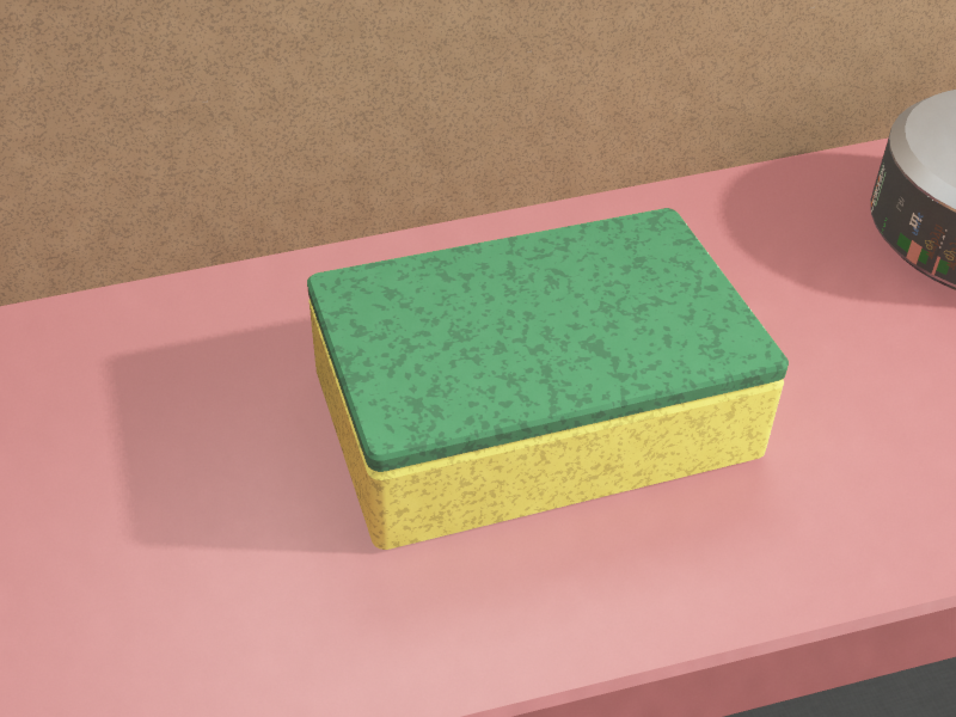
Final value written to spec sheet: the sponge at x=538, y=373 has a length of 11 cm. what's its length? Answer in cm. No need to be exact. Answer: 11 cm
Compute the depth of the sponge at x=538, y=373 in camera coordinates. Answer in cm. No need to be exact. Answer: About 28 cm
